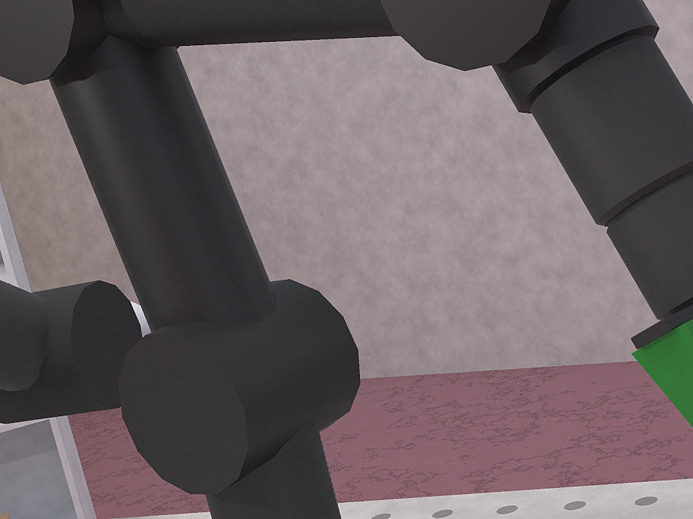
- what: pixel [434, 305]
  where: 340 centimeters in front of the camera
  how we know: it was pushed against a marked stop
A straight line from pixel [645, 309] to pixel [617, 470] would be 68.6 centimeters long.
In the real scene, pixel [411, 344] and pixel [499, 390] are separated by 36.4 centimeters, point to point.
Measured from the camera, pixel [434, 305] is 340 centimeters away.
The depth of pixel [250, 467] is 63.5 centimeters.
